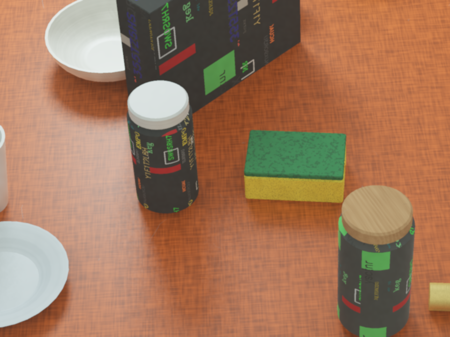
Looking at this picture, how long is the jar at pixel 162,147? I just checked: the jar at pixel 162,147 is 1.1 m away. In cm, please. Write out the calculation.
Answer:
Depth = 110.0 cm, as given
Endpoints: (155, 81), (170, 213)
Apparent size = sqrt((170 - 155)^2 + (213 - 81)^2) = 133 px
Focal length ≈ 1400 px
Real size = depth * apparent size / focal length = 110.0 * 133 / 1400 = 10.4 cm
